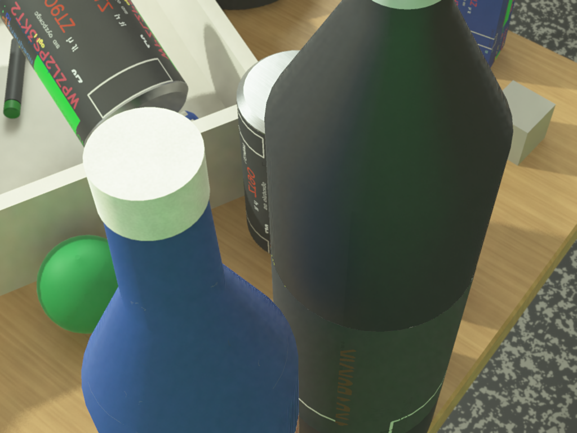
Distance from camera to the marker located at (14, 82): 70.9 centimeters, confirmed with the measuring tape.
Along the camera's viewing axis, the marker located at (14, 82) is 70.9 centimeters out.
